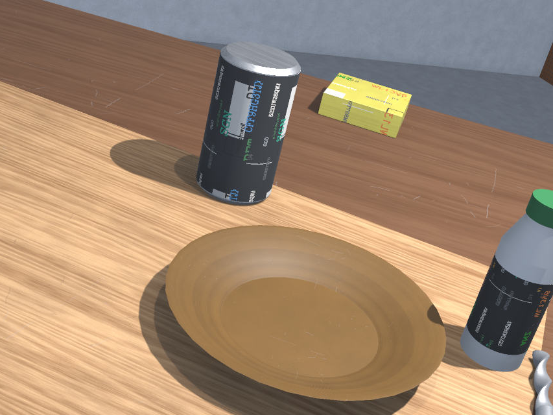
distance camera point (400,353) Roughly 529 millimetres.
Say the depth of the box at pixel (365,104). Roughly 891 millimetres.
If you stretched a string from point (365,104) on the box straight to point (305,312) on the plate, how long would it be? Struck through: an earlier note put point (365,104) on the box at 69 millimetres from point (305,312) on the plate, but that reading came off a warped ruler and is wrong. Roughly 389 millimetres.
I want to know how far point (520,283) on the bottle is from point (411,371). Roughly 93 millimetres.
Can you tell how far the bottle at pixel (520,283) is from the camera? Roughly 522 millimetres.
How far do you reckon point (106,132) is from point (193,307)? Roughly 284 millimetres.
